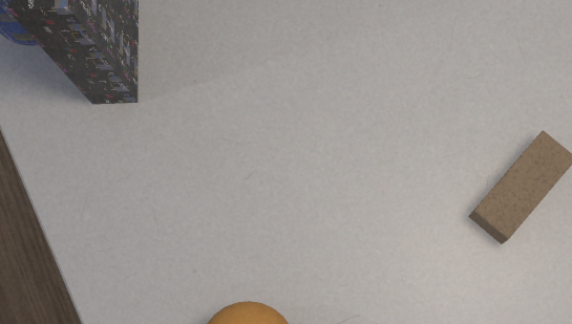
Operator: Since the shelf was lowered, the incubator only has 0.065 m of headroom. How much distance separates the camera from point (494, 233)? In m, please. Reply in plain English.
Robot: Relative to the camera, point (494, 233) sits at a depth of 0.665 m.
